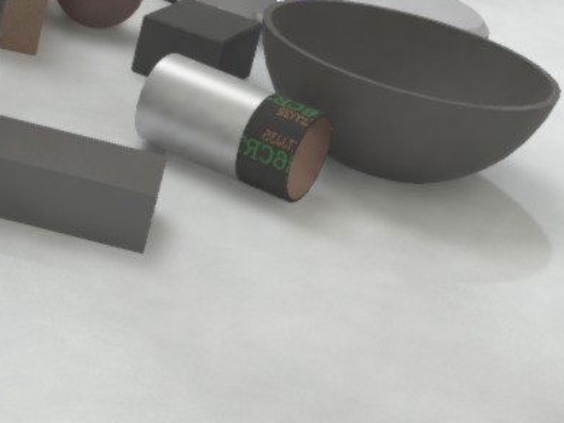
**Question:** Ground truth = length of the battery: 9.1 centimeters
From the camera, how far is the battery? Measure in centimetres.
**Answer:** ~77.5 centimeters

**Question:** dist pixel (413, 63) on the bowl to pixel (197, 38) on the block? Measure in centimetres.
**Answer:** ~12.3 centimeters

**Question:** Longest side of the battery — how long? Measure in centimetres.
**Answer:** 9.1 centimeters

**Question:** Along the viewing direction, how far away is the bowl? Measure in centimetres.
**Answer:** ~92.5 centimeters

